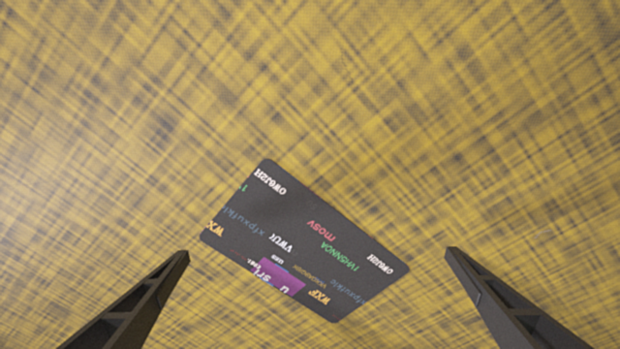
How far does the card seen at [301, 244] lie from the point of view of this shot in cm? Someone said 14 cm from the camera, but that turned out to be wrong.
~12.2 cm

